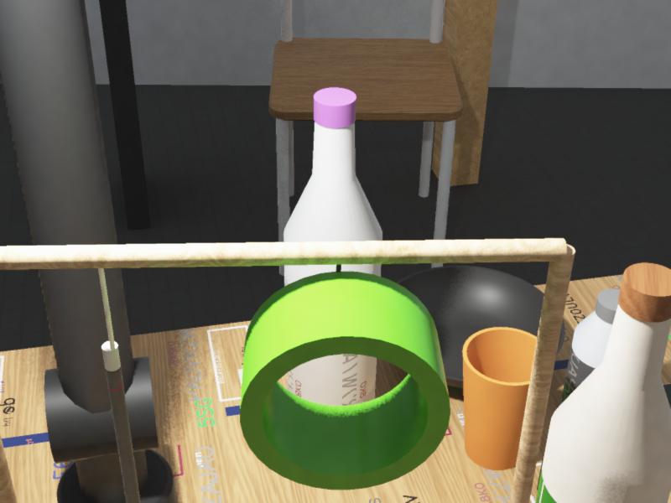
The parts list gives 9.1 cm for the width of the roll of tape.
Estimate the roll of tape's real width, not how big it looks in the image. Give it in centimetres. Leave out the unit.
9.1
